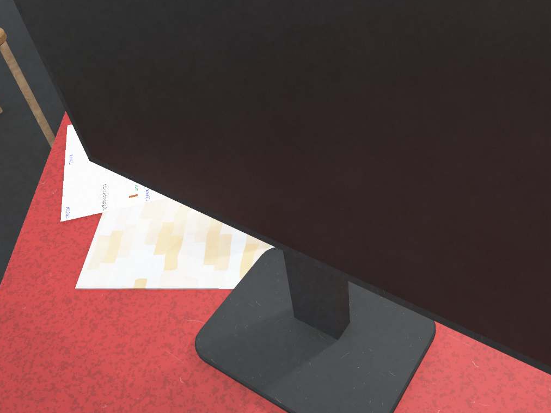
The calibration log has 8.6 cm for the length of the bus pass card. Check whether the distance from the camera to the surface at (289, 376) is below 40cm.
no
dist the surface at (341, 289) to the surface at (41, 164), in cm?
175.2cm
